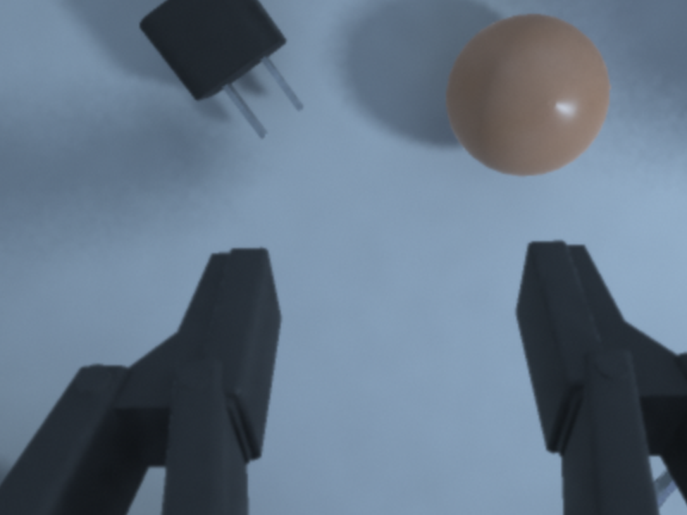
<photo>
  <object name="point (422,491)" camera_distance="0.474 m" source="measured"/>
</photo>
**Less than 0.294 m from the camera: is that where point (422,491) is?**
no

